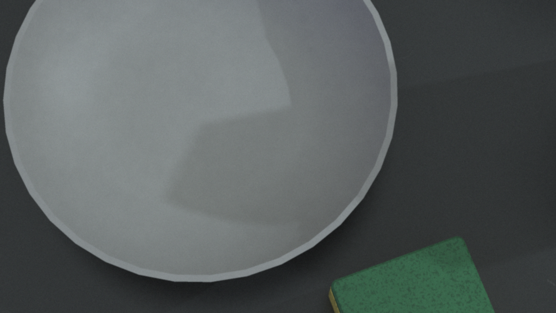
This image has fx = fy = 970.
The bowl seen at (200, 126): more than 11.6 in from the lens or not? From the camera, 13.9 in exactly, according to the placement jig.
Yes

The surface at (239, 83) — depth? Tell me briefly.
The depth is 14.1 in.

